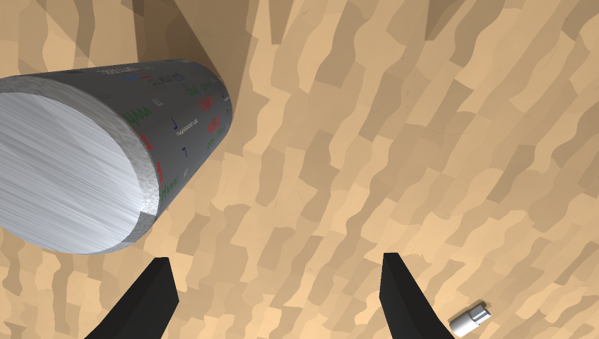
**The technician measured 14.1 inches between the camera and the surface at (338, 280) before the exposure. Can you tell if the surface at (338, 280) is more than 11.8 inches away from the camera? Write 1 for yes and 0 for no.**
1

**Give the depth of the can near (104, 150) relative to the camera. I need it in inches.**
4.5

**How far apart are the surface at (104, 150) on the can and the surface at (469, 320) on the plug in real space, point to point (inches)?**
17.6

